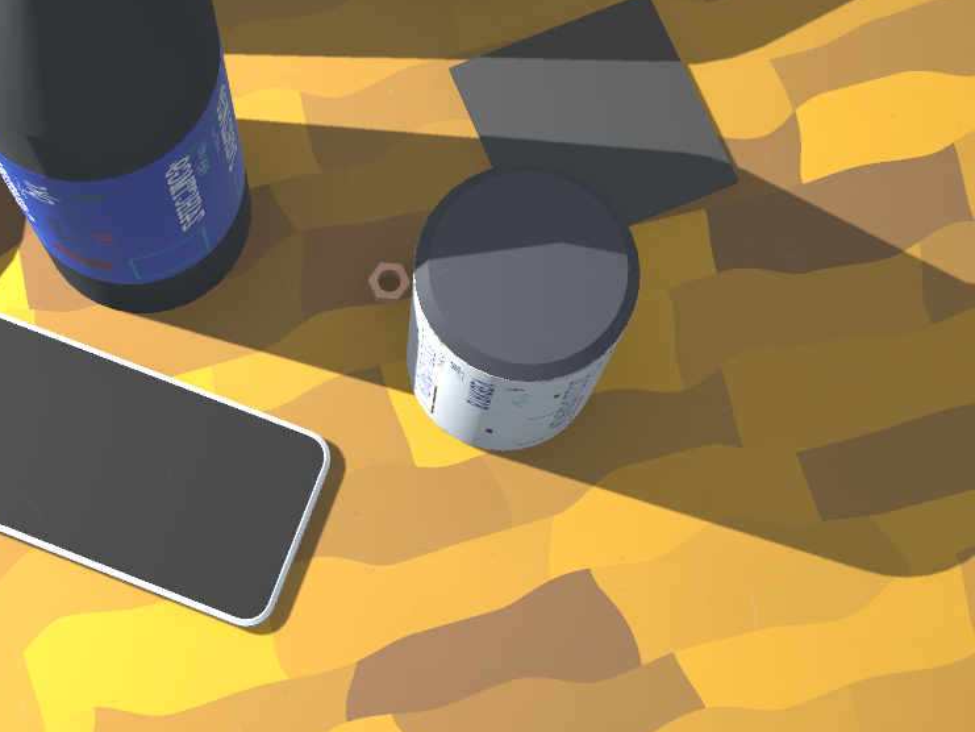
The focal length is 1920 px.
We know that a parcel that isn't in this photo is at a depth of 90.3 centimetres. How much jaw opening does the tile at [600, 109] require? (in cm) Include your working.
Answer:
Distance from the camera ≈ 69.6 cm
Edge pixels: (493, 165), (692, 85)
Apparent span = √((692 − 493)² + (165 − 85)²) = 214 px
Real span = distance from the camera × apparent span ÷ focal length = 69.6 × 214 ÷ 1920 = 7.8 cm
